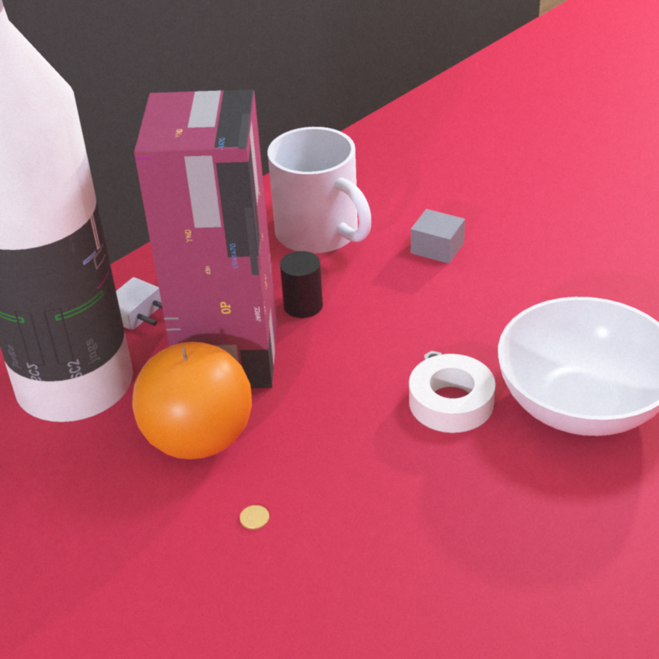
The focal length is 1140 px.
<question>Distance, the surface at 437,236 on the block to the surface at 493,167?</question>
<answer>About 15.1 cm.</answer>
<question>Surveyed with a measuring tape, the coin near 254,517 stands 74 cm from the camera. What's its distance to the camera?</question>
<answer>74 cm.</answer>
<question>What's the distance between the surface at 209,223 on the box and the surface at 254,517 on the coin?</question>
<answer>About 19.3 cm.</answer>
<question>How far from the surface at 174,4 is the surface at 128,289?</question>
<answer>About 51.7 cm.</answer>
